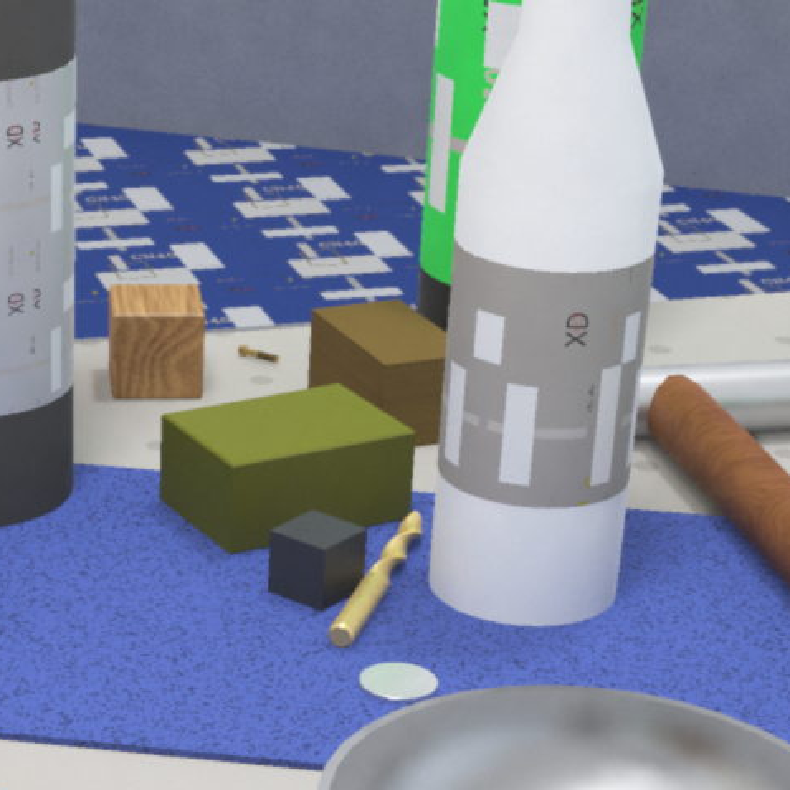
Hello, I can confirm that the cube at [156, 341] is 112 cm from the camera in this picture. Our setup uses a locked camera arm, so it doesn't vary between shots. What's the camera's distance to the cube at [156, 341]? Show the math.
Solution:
Depth = 112.0 cm, as given
So the depth is 112.0 cm.
